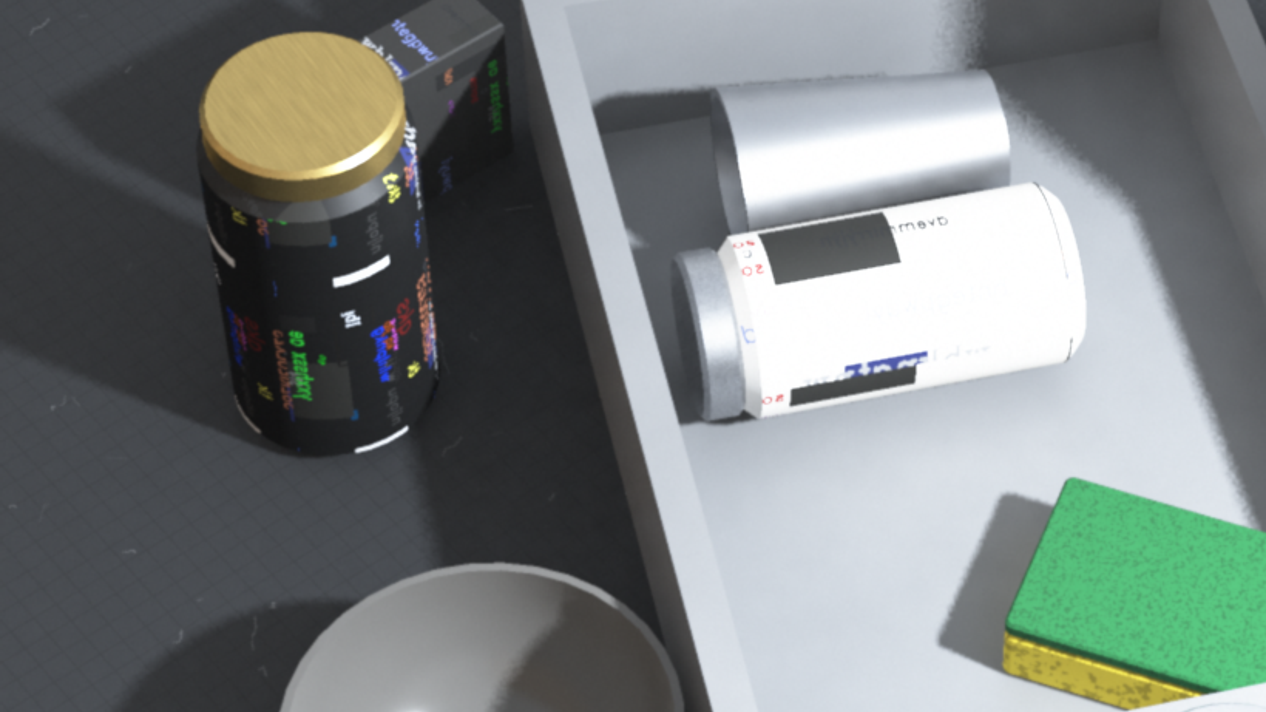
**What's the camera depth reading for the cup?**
About 1.57 m.

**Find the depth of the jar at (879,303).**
Somewhere near 1.52 m.

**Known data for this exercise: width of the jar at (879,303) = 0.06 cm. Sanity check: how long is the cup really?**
It's 0.11 m long.

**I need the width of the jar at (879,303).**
About 0.06 m, going by the photo. Is 0.06 cm a typo?

